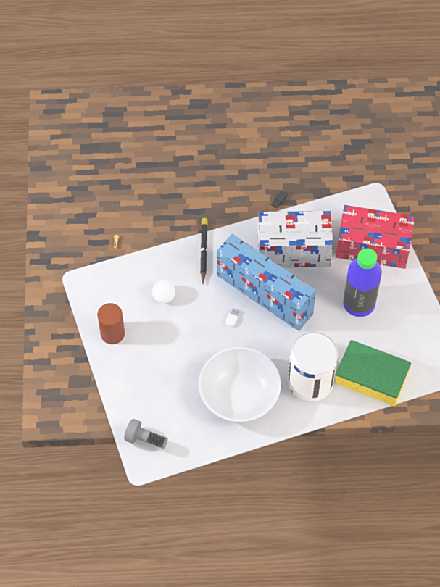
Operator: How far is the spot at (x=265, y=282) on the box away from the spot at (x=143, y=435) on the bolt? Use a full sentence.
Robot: The Euclidean distance from the spot at (x=265, y=282) on the box to the spot at (x=143, y=435) on the bolt measures 0.32 metres.
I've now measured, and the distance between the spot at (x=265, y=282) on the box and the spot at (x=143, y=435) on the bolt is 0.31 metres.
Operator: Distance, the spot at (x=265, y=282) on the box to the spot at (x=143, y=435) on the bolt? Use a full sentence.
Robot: From the spot at (x=265, y=282) on the box to the spot at (x=143, y=435) on the bolt it is 0.31 metres.
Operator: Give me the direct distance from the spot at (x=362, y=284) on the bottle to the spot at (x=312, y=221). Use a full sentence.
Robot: Measured in 3D, the distance from the spot at (x=362, y=284) on the bottle to the spot at (x=312, y=221) is 0.16 metres.
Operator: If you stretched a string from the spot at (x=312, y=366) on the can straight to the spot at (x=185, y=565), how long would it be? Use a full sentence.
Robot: The segment joining the spot at (x=312, y=366) on the can and the spot at (x=185, y=565) has a length of 0.76 metres.
